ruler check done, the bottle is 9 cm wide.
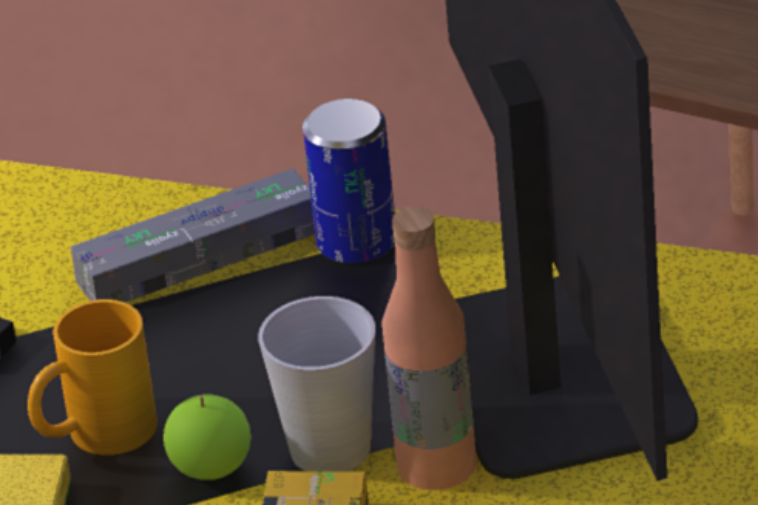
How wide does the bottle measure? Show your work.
Physical size = 9.0 cm (your figure)
There's nothing to calculate: the width is 9.0 cm.
